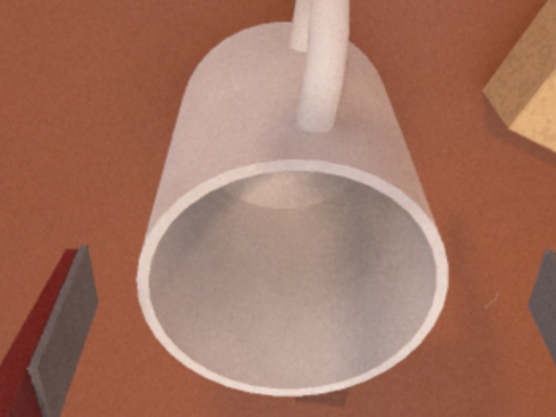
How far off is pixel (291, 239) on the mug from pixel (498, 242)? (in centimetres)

That's roughly 10.3cm.

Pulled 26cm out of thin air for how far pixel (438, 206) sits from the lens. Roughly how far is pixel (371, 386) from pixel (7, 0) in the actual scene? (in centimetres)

About 25.7cm apart.

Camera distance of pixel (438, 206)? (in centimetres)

Maybe 28.2cm.

